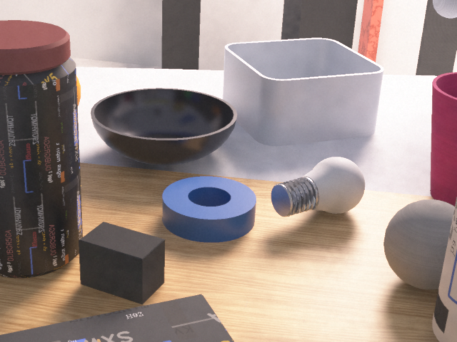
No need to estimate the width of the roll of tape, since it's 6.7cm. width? 6.7cm
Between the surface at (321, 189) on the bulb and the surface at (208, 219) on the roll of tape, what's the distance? 8.9cm
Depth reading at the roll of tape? 52.8cm
